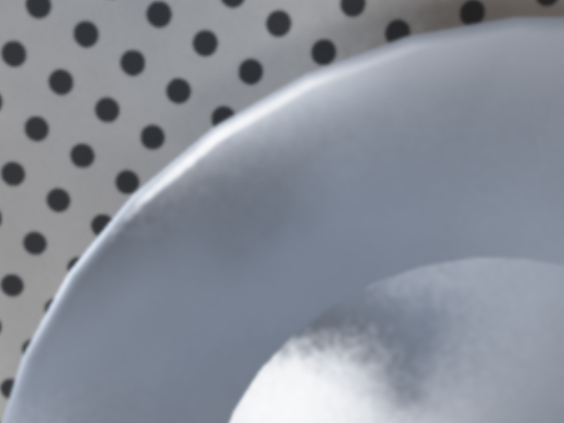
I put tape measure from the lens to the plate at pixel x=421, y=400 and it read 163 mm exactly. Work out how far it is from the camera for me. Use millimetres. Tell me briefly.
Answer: Using the given value, 163 mm.
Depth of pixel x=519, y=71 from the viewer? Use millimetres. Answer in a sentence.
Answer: It's 138 mm away.
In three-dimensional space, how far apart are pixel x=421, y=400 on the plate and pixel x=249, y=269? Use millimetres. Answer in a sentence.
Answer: I get 53 mm.
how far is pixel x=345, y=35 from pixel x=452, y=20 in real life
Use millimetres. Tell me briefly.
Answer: Straight line: 23 mm.
